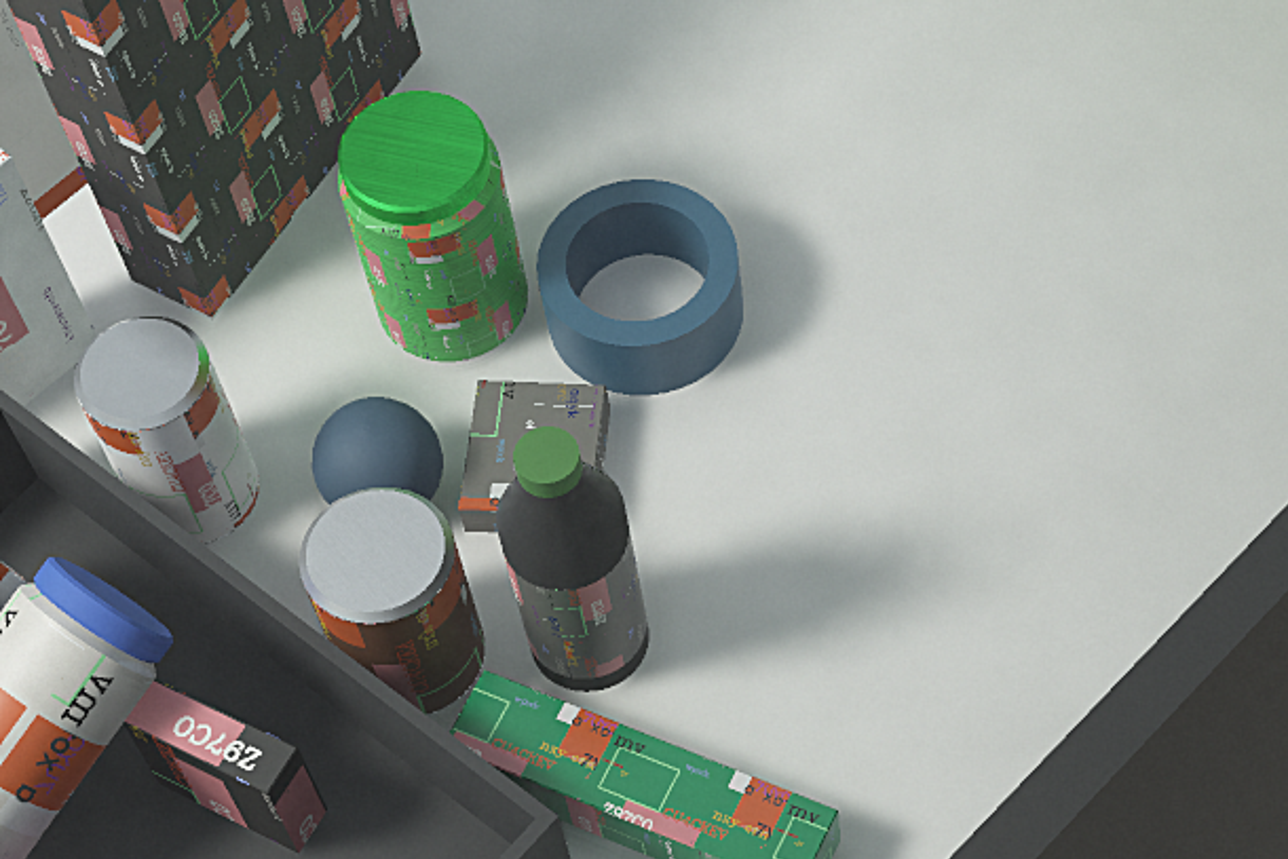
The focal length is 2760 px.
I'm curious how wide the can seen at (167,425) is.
0.06 m.
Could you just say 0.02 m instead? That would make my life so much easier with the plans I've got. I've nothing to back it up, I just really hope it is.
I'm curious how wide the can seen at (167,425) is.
0.06 m.
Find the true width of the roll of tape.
0.1 m.
